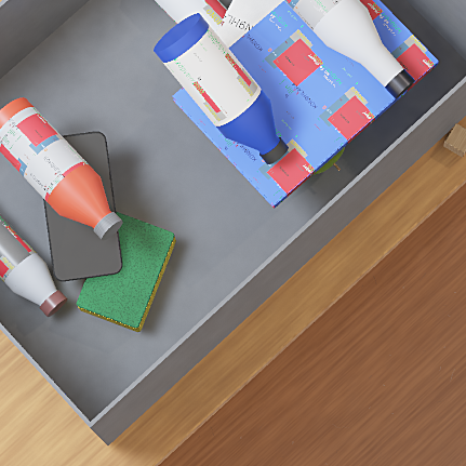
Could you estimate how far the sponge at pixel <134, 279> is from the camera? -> 2.59m
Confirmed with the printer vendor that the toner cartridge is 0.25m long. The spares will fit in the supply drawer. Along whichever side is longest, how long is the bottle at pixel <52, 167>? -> 0.18m
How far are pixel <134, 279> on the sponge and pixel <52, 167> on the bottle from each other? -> 0.18m
